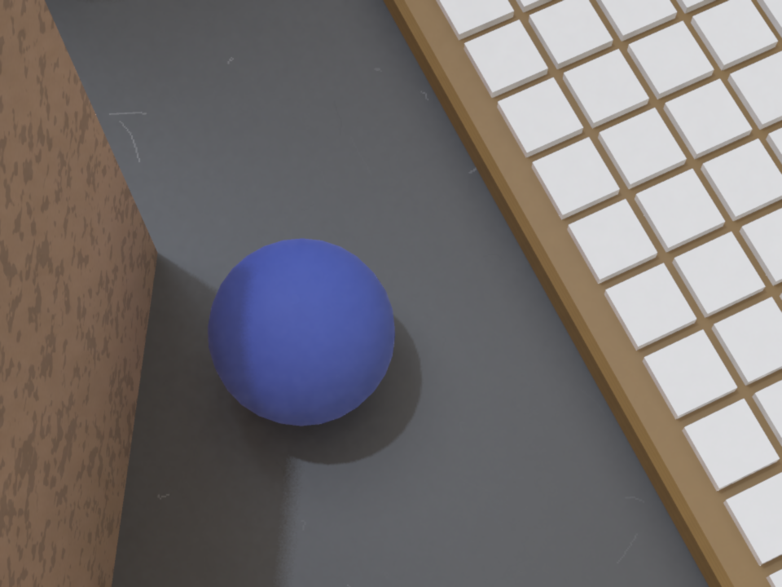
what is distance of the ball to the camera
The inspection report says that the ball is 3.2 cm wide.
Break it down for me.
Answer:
True size: about 3.2 cm, as given
Endpoints: (213, 361), (390, 302)
Apparent size = sqrt((390 - 213)^2 + (361 - 302)^2) = 187 px
Focal length: about 1400 px
Distance from the camera = focal length * true size / apparent size = 1400 * 3.2 / 187 = 24.0 cm
